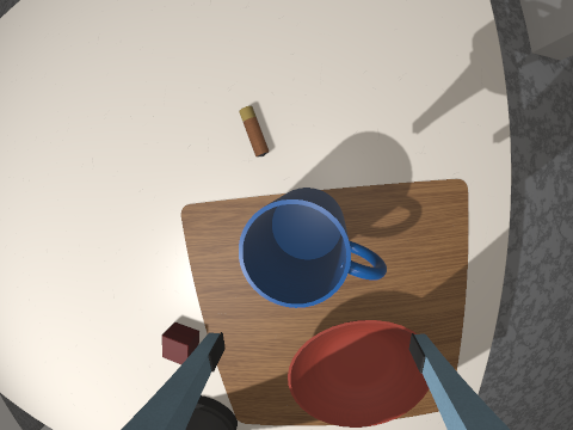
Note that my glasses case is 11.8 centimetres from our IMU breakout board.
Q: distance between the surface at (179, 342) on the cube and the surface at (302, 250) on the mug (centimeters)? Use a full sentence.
The Euclidean distance from the surface at (179, 342) on the cube to the surface at (302, 250) on the mug measures 18 centimetres.
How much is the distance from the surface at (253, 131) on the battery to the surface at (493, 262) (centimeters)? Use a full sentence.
Taking depth into account, the surface at (253, 131) on the battery and the surface at (493, 262) are 29.4 centimetres apart.
